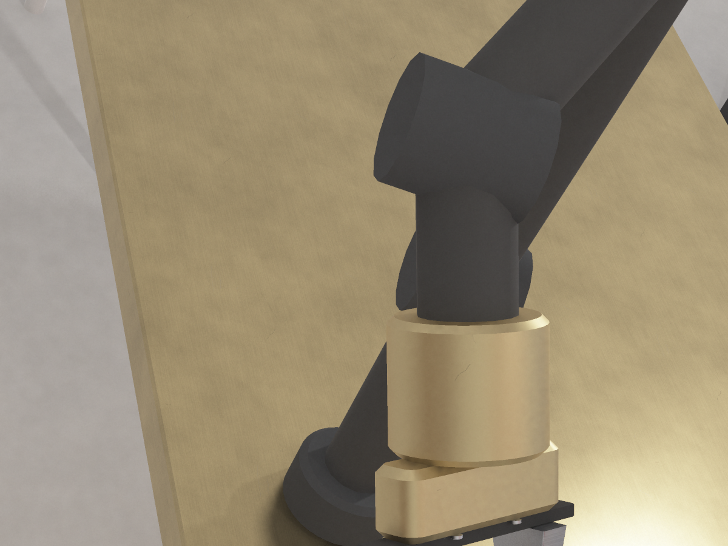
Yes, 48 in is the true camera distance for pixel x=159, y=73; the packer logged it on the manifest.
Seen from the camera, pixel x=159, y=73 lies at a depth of 48 in.
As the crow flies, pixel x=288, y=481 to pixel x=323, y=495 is 1.1 in.
